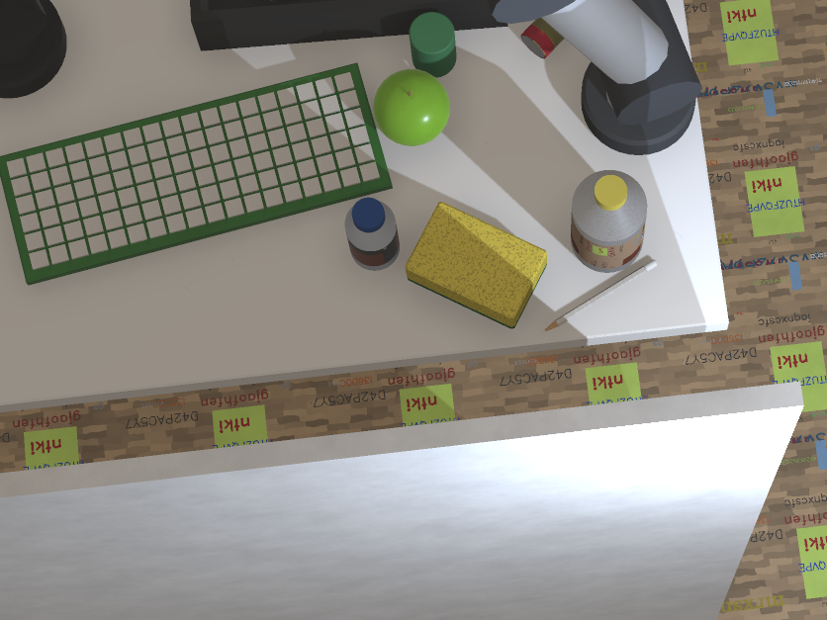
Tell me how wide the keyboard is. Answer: 0.13 m
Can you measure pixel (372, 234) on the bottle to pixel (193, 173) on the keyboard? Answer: 0.21 m
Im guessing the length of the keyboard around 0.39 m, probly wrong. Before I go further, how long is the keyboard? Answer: 0.36 m
